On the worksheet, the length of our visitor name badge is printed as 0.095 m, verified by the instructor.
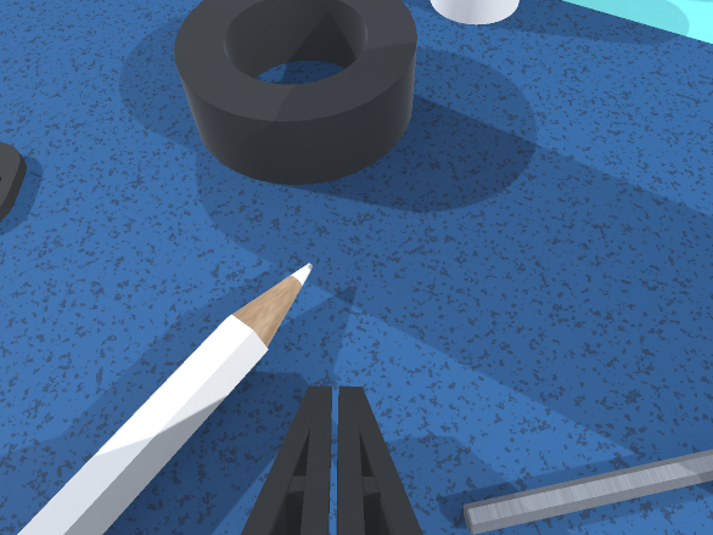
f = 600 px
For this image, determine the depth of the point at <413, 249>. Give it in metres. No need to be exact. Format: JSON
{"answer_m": 0.12}
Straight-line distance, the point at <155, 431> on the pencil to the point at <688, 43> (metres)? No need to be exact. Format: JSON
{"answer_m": 0.16}
